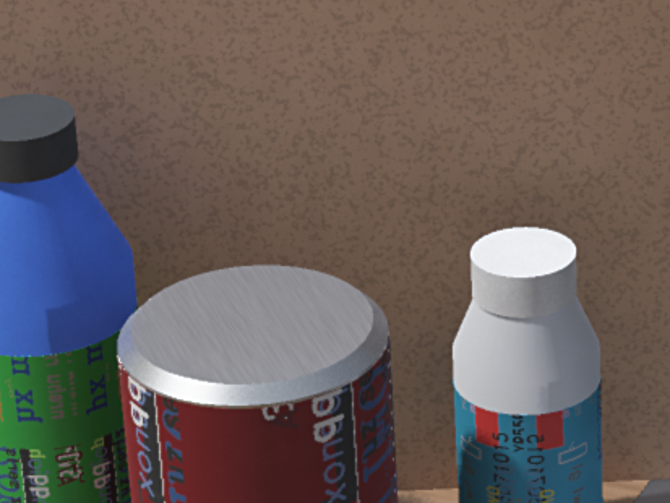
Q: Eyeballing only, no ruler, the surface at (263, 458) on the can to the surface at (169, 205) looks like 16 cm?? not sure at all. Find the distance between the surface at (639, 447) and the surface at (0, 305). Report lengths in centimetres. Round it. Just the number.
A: 21
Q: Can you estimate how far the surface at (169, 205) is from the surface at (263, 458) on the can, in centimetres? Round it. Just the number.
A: 13
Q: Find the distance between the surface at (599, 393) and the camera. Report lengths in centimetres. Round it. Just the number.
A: 98
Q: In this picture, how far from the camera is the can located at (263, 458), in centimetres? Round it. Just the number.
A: 89
